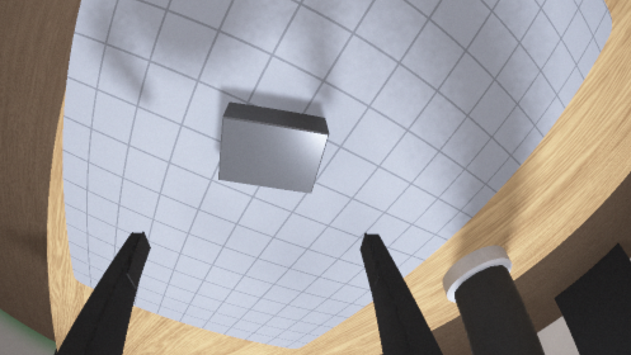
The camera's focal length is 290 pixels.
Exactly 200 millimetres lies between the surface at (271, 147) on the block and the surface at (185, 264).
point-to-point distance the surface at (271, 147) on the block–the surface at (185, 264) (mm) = 200
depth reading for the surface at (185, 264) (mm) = 300
